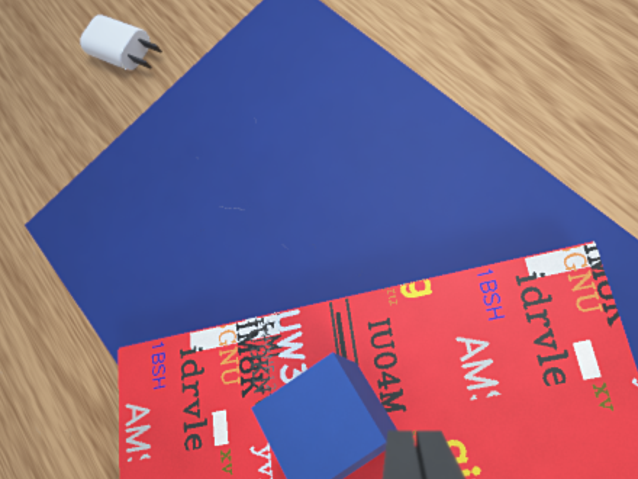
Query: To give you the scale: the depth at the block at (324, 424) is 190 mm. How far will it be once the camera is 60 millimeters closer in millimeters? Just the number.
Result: 130
